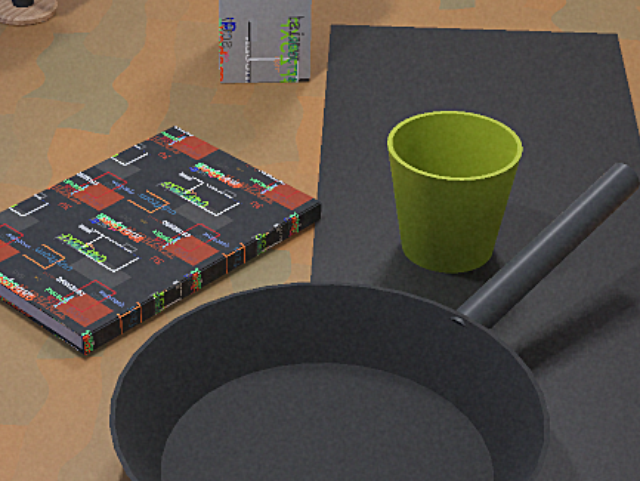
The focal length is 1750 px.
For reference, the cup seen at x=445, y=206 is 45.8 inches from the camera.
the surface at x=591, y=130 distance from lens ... 53.9 inches
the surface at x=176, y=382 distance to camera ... 42 inches
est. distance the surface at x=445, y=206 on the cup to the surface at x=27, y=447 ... 12.6 inches
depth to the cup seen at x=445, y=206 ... 45.8 inches
